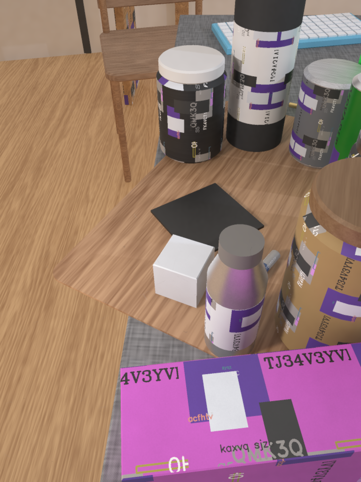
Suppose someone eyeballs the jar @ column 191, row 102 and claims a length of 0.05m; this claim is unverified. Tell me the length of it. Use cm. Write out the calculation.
Depth ~ 51.7 cm
Endpoints: (191, 45), (191, 163)
Size in pixels = 163 - 45 = 118 px
Focal length ~ 420 px
True size = depth * size in pixels / focal length = 51.7 * 118 / 420 = 14.5 cm
